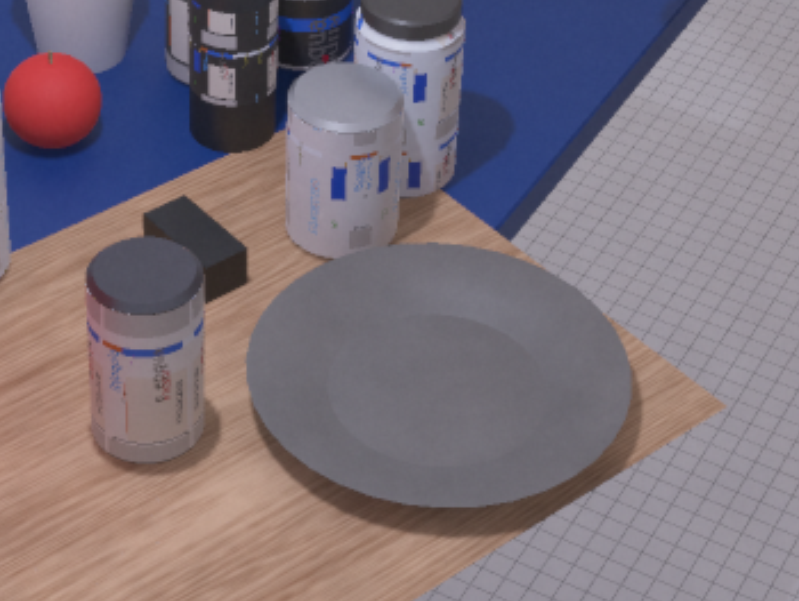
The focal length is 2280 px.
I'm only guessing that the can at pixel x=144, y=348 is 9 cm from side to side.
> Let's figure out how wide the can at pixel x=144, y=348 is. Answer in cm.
6 cm.
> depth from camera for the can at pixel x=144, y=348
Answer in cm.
126 cm.
